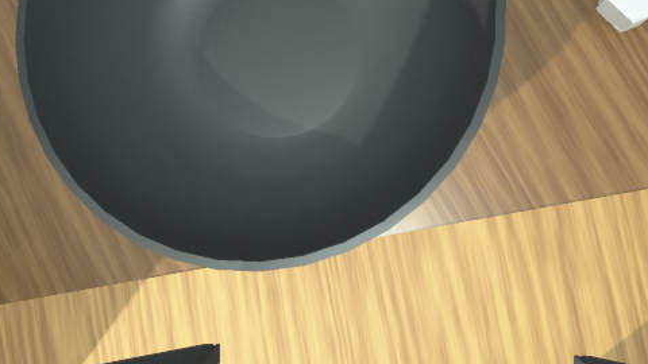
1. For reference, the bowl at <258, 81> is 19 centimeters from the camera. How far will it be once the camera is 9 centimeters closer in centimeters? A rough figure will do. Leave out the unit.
10
